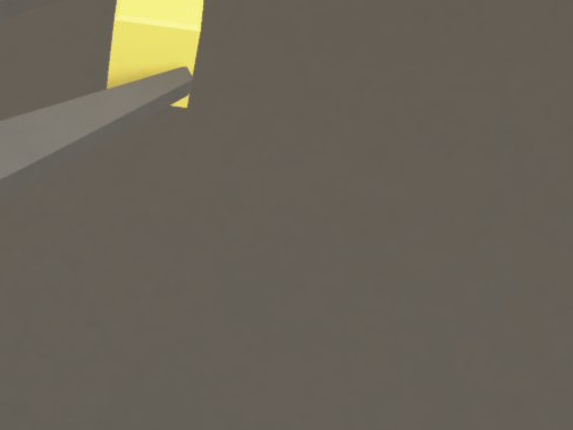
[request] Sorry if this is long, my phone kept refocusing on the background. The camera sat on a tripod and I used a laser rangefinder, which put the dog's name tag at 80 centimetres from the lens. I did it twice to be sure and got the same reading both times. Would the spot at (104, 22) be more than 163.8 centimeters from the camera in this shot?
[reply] Yes
